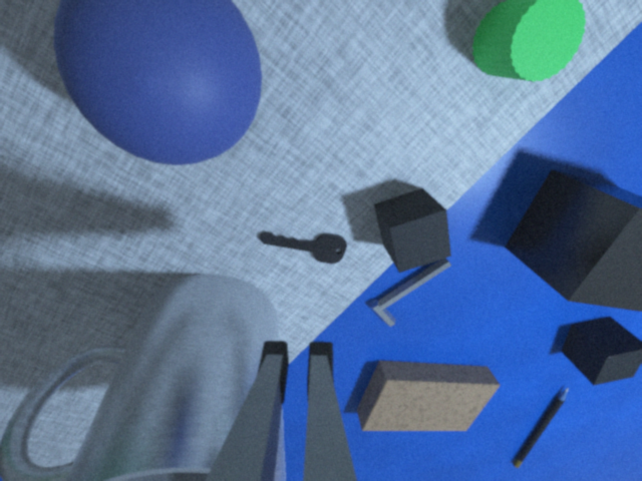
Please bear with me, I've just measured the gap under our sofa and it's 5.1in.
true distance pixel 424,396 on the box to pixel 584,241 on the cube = 6.6in
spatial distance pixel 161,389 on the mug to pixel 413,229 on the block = 5.4in
